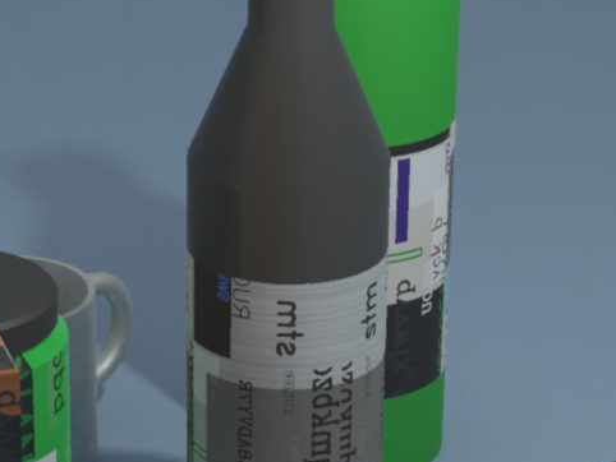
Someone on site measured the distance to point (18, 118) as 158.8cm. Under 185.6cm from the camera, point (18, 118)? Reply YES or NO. YES
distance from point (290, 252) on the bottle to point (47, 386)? 11.1cm
